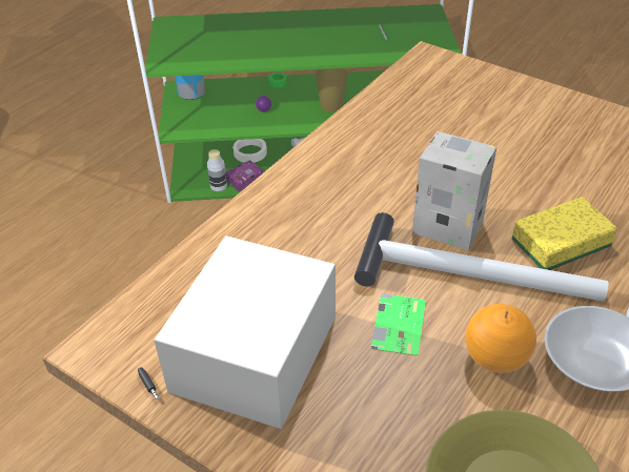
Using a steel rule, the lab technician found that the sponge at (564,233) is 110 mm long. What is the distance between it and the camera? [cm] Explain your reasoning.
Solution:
Physical span ≈ 11.0 cm, as given
Edge pixels: (522, 249), (606, 218)
Apparent span = √((606 − 522)² + (249 − 218)²) = 90 px
Focal length ≈ 760 px
Distance from the camera = focal length × physical span ÷ apparent span = 760 × 11.0 ÷ 90 = 92.9 cm
